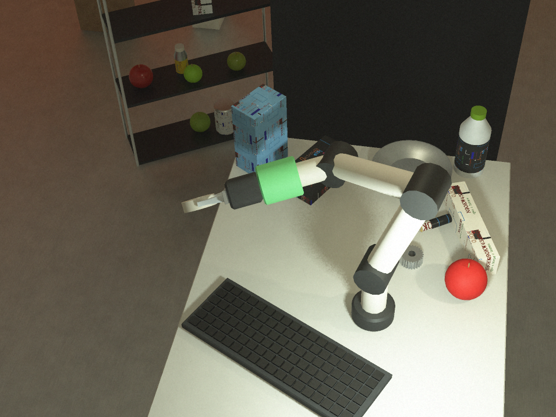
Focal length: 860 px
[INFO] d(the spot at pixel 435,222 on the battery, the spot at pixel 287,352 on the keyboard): 0.41 m
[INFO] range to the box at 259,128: 1.7 m
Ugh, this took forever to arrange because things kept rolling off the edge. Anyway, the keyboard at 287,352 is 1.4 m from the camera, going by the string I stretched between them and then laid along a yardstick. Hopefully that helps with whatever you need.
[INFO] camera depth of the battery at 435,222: 1.59 m
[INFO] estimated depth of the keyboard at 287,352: 1.4 m
